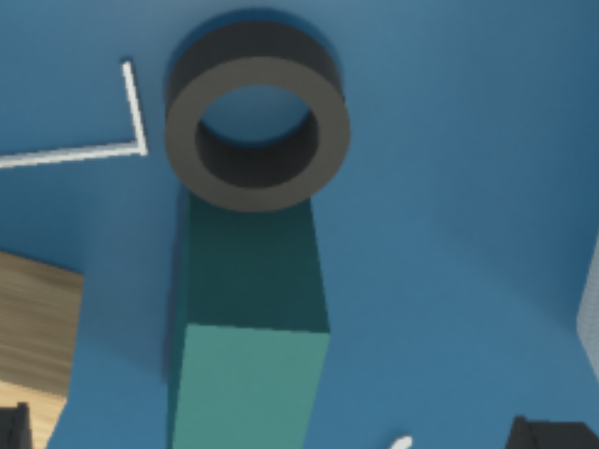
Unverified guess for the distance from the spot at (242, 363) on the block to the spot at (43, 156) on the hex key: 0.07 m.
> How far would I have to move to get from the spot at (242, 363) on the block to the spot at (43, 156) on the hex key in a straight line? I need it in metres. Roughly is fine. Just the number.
0.08
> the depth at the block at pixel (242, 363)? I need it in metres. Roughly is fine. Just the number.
0.24
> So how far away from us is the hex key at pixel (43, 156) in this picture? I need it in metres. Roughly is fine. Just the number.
0.26
